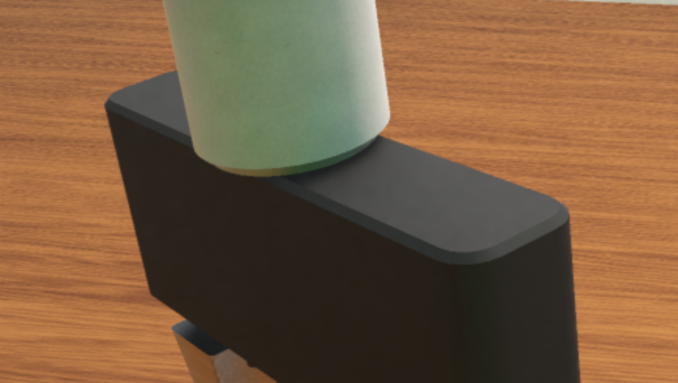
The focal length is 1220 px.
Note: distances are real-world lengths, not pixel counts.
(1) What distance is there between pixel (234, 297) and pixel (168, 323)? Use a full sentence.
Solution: The direct distance between pixel (234, 297) and pixel (168, 323) works out to 93 cm.
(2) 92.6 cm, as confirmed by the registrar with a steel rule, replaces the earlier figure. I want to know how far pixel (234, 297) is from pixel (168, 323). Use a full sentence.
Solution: Between pixel (234, 297) and pixel (168, 323), the distance is 92.6 cm.
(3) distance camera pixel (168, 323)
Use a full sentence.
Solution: Along the camera's viewing axis, pixel (168, 323) is 118.9 cm out.
